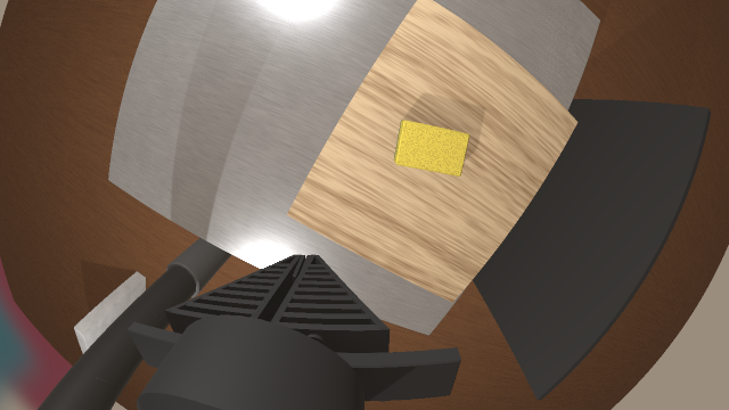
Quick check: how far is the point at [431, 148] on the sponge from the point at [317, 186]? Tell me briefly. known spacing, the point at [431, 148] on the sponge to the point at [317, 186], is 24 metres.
24 metres can't be right. It looks like about 0.188 metres.
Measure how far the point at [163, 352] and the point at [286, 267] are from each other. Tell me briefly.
Straight line: 0.066 metres.
